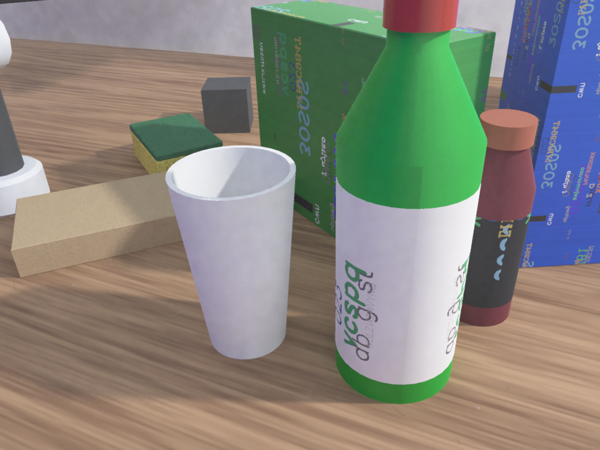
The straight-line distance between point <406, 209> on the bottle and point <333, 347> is 5.2 inches.
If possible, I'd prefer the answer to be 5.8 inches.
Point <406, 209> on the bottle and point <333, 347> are 5.2 inches apart.
